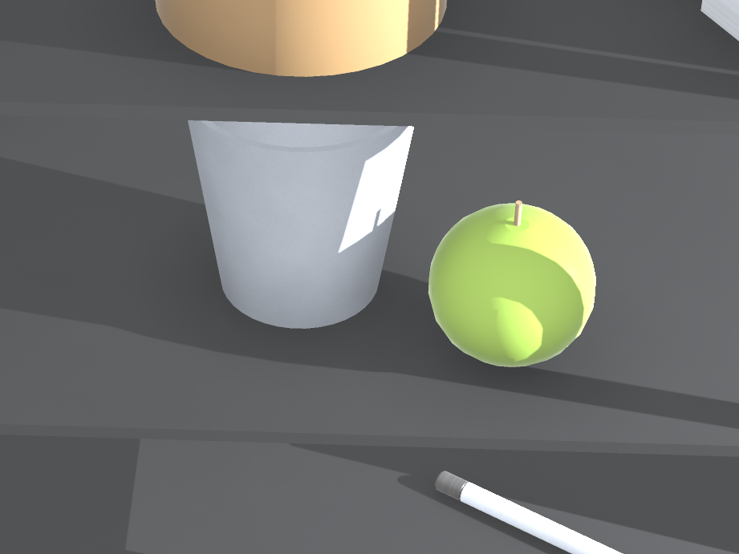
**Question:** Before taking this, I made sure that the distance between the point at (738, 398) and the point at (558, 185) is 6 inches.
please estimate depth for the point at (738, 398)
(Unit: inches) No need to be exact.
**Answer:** 34 inches.

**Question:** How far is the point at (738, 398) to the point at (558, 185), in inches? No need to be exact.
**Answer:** 6 inches.

